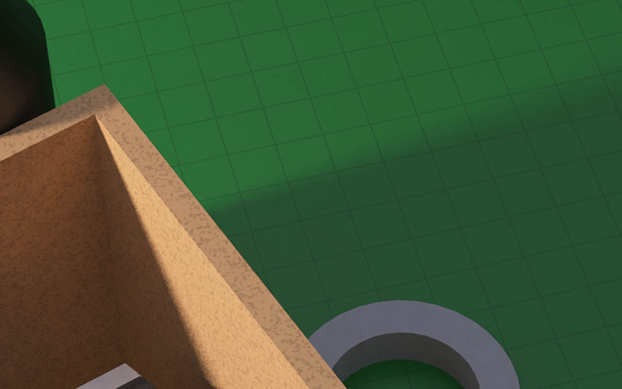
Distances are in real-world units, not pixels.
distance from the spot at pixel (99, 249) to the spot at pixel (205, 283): 4.5 in
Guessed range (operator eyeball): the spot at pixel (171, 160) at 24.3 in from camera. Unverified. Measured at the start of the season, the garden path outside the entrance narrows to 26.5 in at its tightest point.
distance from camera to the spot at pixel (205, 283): 39.6 in
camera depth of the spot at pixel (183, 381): 43.6 in
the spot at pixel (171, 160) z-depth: 51.1 in
